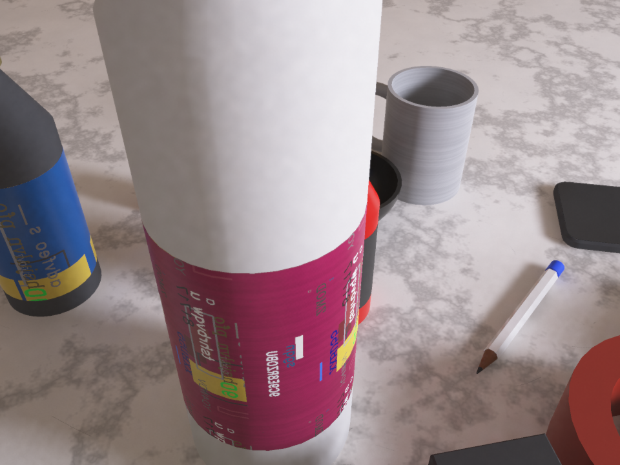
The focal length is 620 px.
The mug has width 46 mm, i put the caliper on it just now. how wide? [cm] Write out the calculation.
Actual size = 4.6 cm (your figure)
There's nothing to calculate: the width is 4.6 cm.
